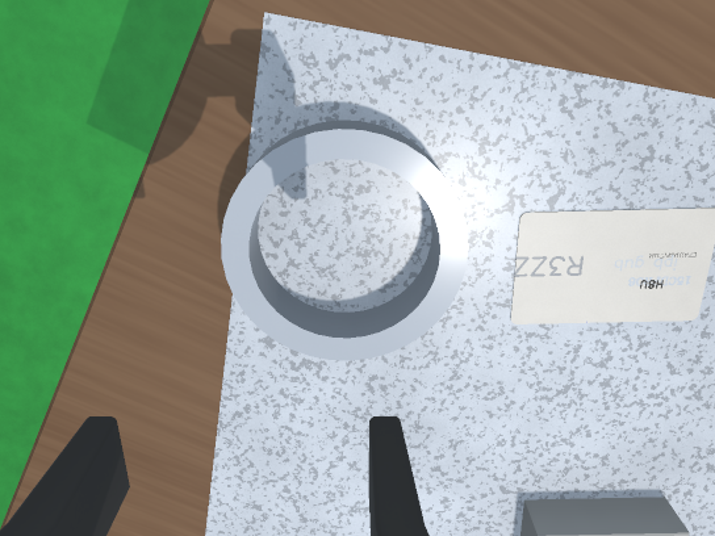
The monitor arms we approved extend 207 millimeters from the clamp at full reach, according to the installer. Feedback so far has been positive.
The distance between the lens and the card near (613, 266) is 252 millimeters.
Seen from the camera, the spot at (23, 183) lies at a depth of 1069 millimeters.
